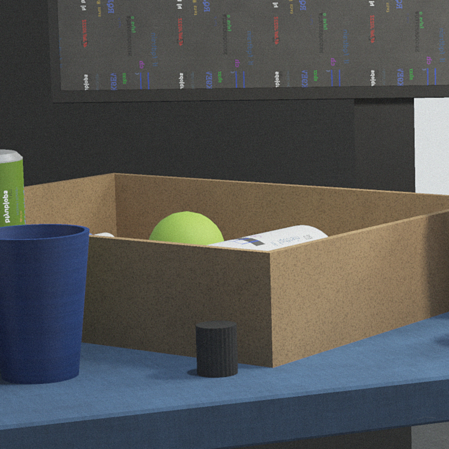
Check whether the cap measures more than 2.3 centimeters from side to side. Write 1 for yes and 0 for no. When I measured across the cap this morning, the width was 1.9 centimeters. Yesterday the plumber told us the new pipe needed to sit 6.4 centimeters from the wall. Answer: 0.
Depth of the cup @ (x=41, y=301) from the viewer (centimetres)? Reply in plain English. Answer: 84.9 centimeters.
